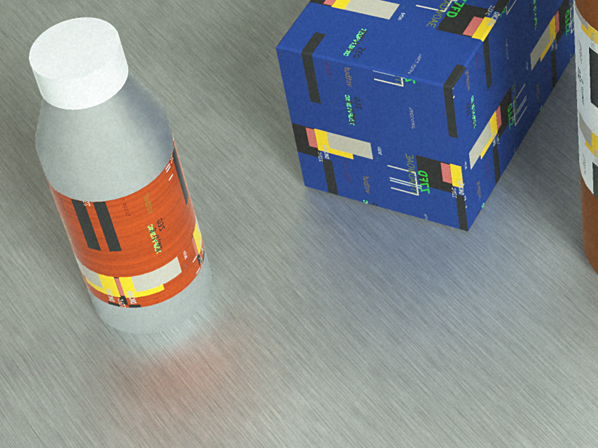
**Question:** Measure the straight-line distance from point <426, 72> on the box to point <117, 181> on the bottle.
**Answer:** Approx. 11.2cm.

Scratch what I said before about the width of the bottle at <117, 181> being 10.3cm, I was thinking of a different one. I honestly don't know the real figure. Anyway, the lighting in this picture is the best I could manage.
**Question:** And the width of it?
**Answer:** Approx. 4.5cm.

